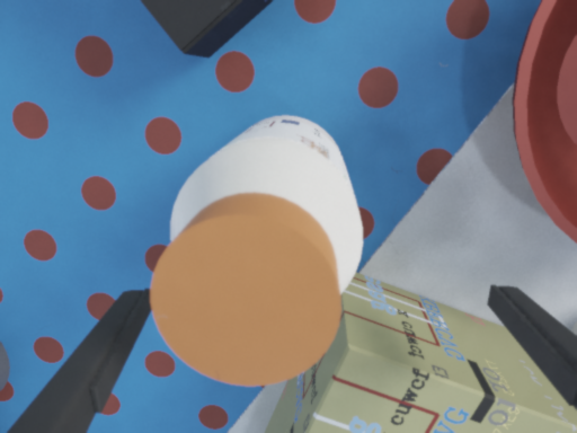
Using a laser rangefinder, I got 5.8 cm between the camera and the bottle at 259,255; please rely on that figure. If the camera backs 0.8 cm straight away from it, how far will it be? 6.6 cm
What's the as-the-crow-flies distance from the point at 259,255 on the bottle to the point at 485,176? approximately 10.1 cm
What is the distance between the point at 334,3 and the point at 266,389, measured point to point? approximately 13.3 cm
